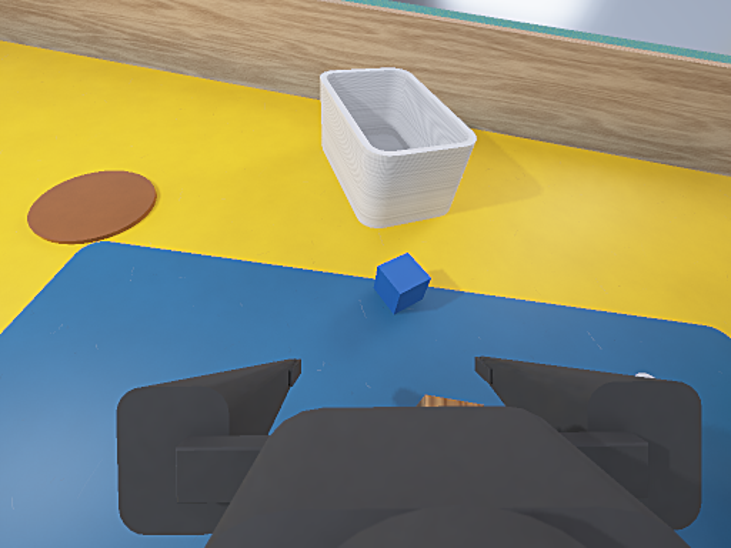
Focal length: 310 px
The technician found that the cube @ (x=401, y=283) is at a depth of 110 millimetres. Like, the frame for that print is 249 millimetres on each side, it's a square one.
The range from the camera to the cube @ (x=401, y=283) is 110 millimetres.
